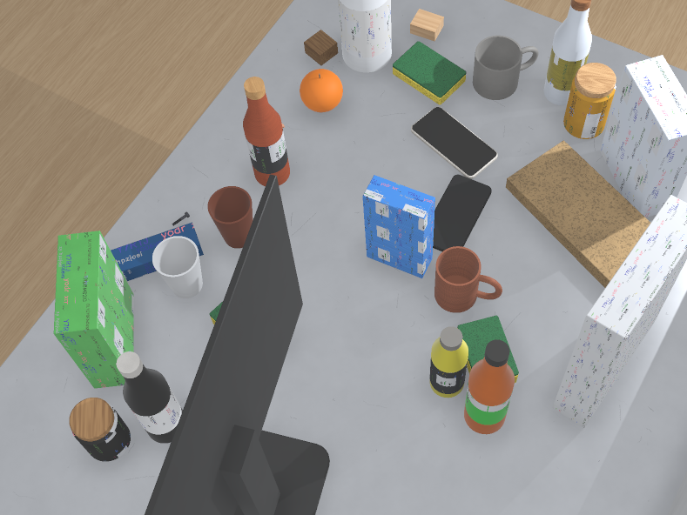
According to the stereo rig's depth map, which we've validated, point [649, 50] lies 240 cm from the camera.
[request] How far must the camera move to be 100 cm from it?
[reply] 140 cm
